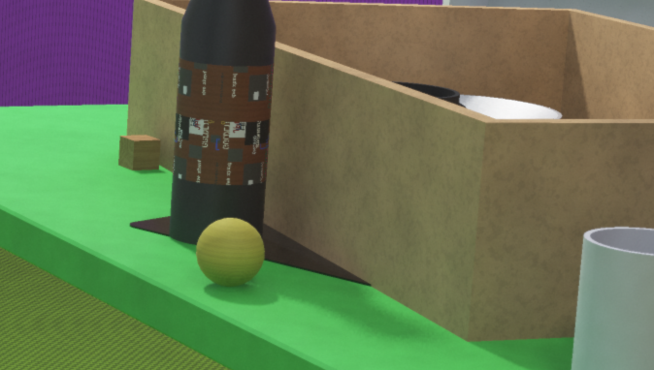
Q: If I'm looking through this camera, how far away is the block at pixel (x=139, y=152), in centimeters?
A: 156.1 cm.
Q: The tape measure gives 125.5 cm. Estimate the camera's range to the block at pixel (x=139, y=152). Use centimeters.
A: 125.5 cm.
